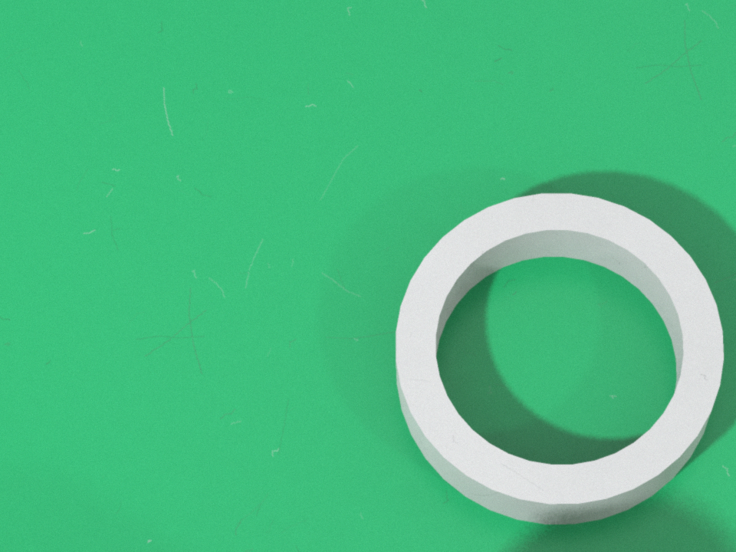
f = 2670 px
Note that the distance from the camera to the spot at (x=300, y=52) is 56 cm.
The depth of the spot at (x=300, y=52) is 56 cm.
